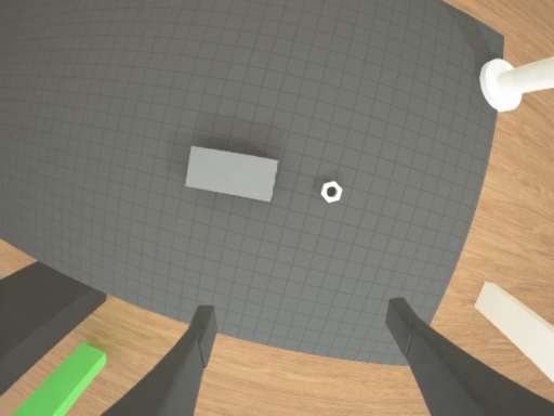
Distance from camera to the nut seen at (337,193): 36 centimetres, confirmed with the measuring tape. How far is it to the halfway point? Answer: 18 centimetres.
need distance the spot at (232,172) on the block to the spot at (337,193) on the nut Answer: 13.4 centimetres.
